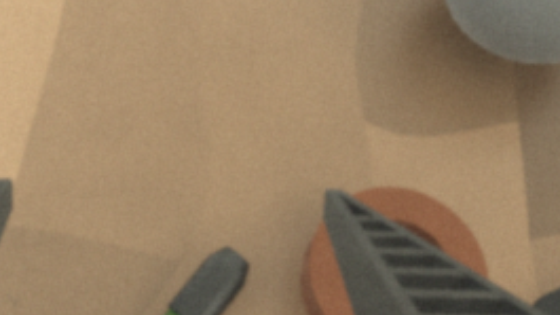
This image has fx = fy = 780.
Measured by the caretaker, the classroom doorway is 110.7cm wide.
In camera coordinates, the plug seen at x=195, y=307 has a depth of 24.1cm.
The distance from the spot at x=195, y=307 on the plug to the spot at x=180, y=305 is 0.5cm.
